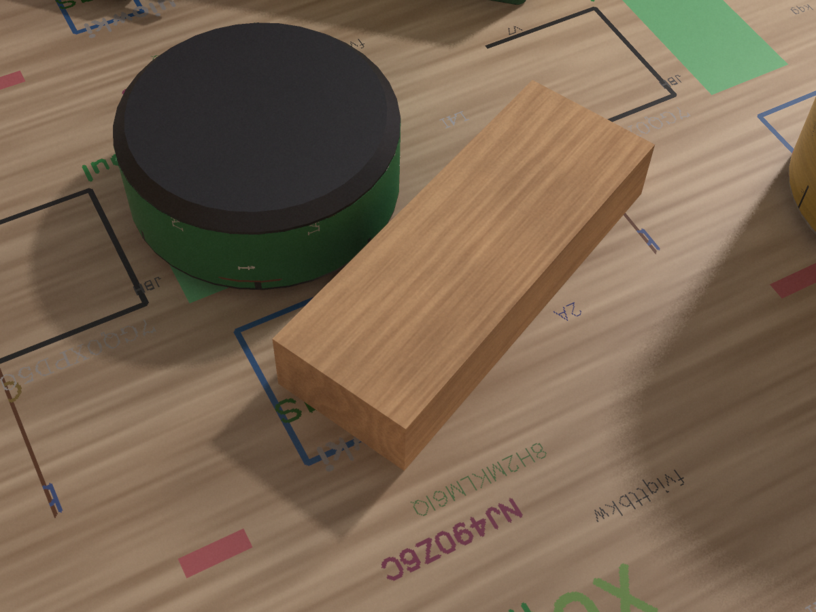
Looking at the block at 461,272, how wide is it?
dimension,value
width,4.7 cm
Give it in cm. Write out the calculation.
Actual size = 4.7 cm (your figure)
There's nothing to calculate: the width is 4.7 cm.
